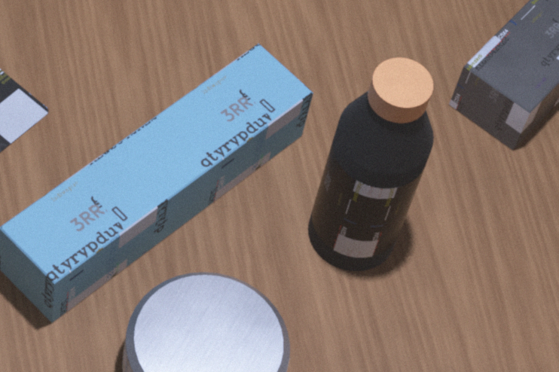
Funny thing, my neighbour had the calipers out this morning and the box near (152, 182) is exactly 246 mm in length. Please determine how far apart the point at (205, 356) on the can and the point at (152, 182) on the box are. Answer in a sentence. The 3D distance between the point at (205, 356) on the can and the point at (152, 182) on the box comes to 130 mm.
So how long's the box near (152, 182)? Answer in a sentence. The longest visible dimension of the box near (152, 182) is 246 mm.
